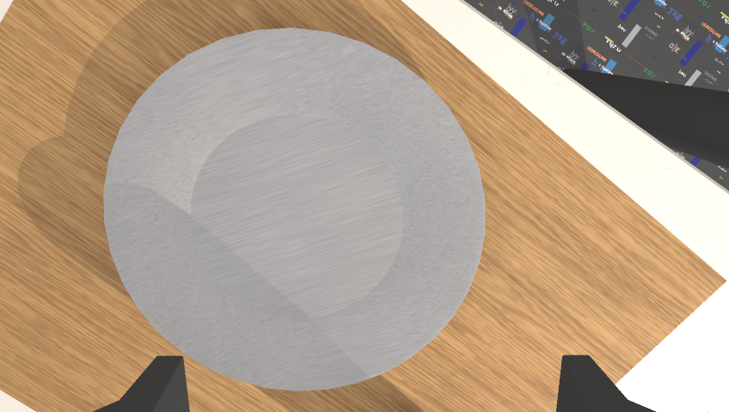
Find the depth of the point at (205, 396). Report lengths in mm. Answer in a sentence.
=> The z-distance from the camera to the point at (205, 396) is 429 millimeters.
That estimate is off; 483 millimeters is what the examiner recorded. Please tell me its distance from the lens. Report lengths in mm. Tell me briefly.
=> The depth of the point at (205, 396) is 483 millimeters.
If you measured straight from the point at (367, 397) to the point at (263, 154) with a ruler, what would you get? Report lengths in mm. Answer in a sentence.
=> In the real scene, the point at (367, 397) and the point at (263, 154) are separated by 228 millimeters, point to point.
